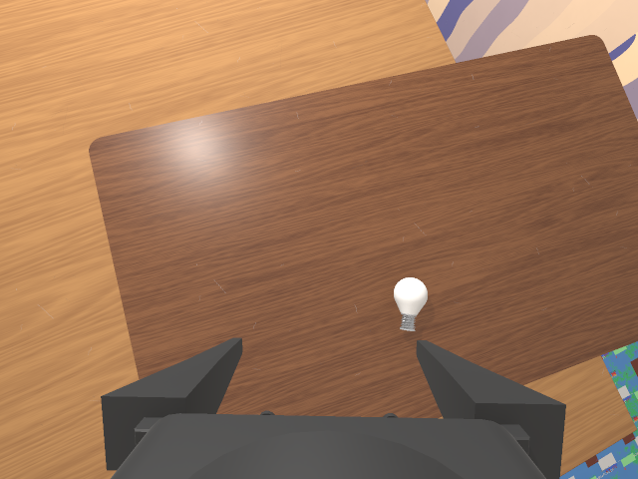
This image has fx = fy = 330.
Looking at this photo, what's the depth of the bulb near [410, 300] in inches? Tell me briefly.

11.1 inches, roughly.

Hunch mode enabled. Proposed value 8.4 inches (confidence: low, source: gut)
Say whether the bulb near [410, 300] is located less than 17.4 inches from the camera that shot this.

yes

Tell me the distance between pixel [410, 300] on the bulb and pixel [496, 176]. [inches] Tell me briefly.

My estimate is 6.6 inches.

